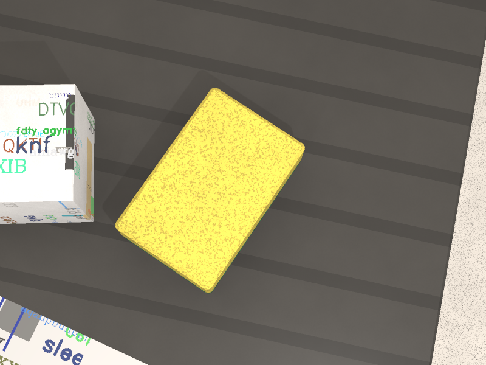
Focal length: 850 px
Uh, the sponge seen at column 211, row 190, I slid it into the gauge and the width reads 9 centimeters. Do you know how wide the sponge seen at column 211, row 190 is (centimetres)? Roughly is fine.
The true width of the sponge seen at column 211, row 190 is 9 centimeters.
